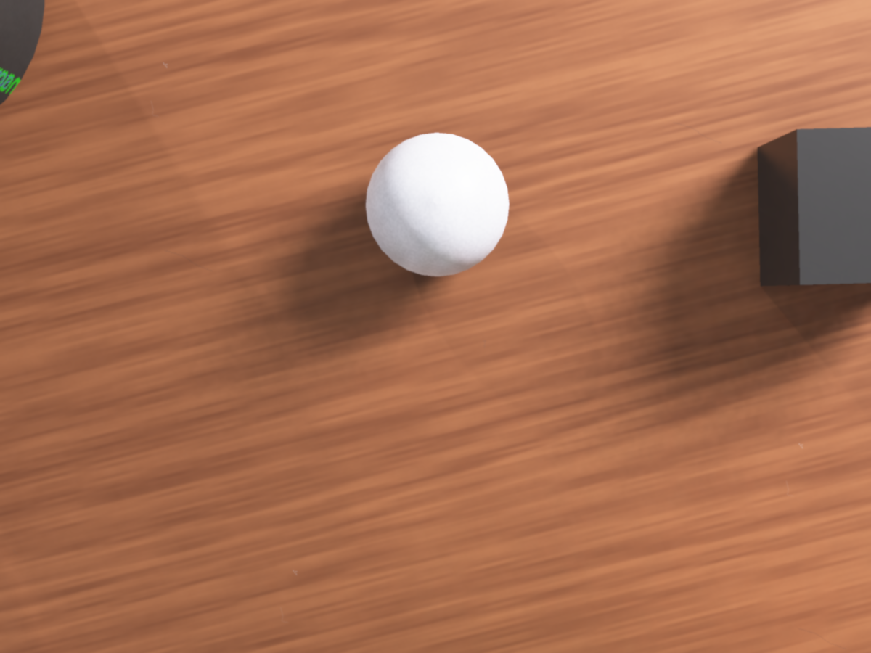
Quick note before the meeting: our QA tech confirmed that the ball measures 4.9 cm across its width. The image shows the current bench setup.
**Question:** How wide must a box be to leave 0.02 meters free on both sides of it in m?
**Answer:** 0.089 meters.

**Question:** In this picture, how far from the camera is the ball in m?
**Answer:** 0.425 meters.

